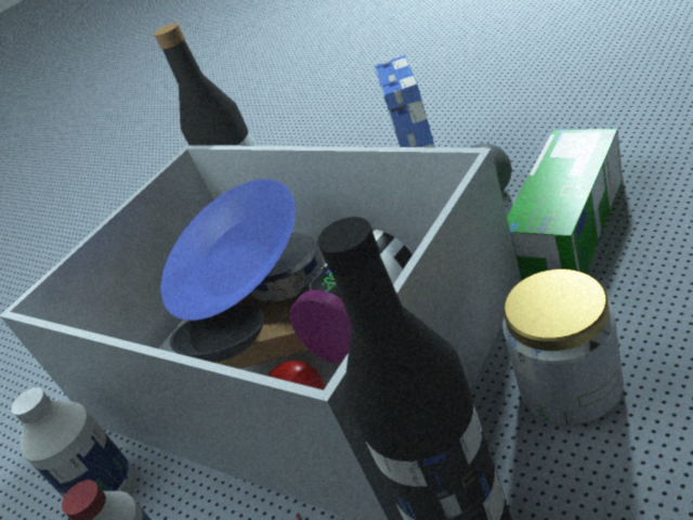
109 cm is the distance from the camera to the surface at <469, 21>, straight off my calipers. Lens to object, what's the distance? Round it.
109 cm
